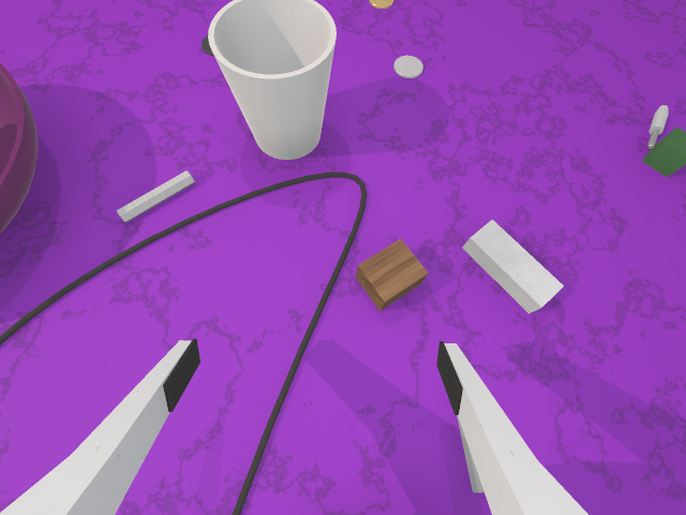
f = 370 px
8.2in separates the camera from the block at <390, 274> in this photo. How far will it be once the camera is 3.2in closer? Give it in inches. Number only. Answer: 5
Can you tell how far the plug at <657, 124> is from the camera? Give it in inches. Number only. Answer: 10.8
